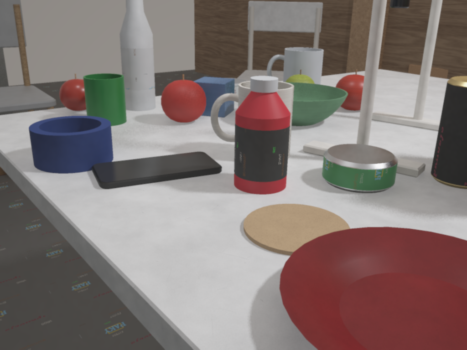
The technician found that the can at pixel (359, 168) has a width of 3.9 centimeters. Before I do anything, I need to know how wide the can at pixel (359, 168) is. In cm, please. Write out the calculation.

Physical span ≈ 3.9 cm (your figure)
So the width is 3.9 cm.
